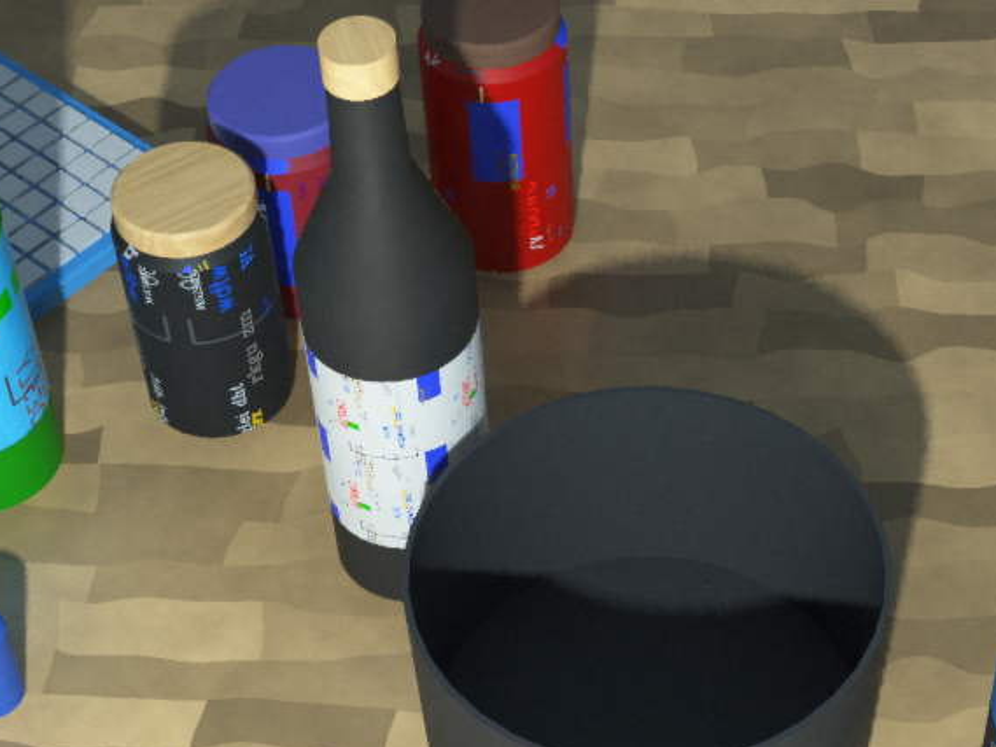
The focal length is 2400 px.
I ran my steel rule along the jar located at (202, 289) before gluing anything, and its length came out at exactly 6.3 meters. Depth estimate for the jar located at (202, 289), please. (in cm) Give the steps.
6.3 meters can't be right, so I'll go by the picture.
True size ≈ 14.8 cm
Endpoints: (172, 143), (231, 435)
Size in the image = √((231 − 172)² + (435 − 143)²) = 298 px
Distance from the camera = focal length × true size / size in the image = 2400 × 14.8 / 298 = 119.2 cm
